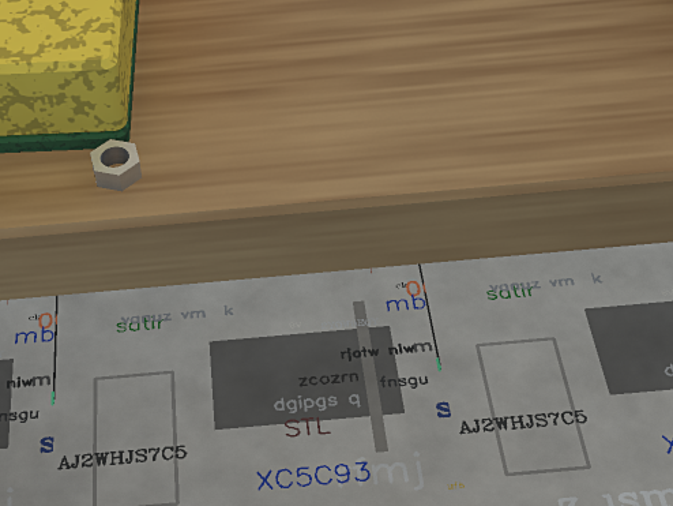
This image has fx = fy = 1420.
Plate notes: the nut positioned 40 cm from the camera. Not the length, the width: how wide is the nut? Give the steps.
Depth ≈ 40.0 cm (as stated)
Endpoints: (94, 169), (137, 160)
Span in the image = √((137 − 94)² + (169 − 160)²) = 44 px
Physical span = depth × span in the image ÷ focal length = 40.0 × 44 ÷ 1420 = 1.2 cm
